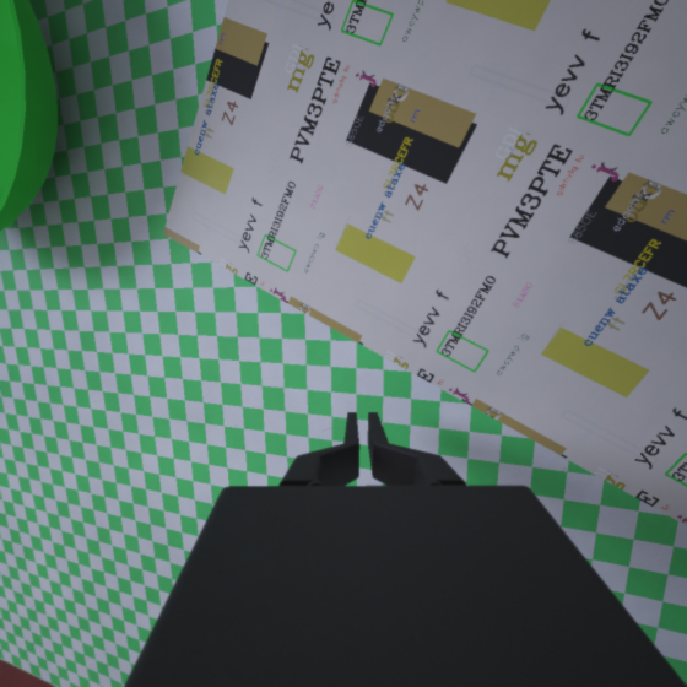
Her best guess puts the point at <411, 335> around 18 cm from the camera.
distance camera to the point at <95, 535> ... 24.8 cm
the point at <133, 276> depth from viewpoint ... 19.4 cm
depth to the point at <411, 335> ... 15.1 cm
